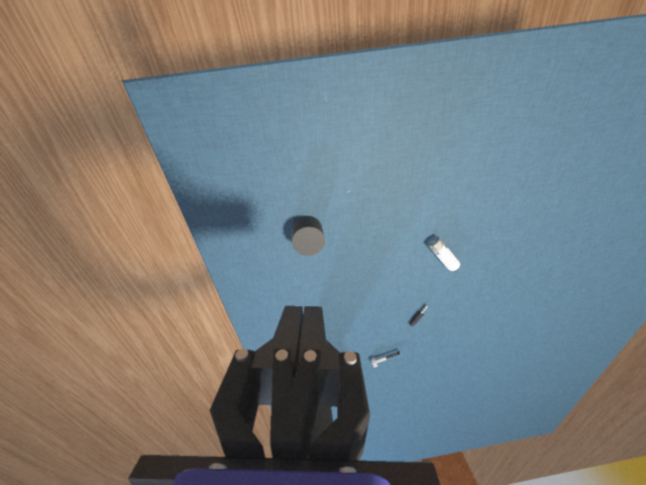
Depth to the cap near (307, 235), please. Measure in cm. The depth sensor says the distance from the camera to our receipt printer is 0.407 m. 22.1
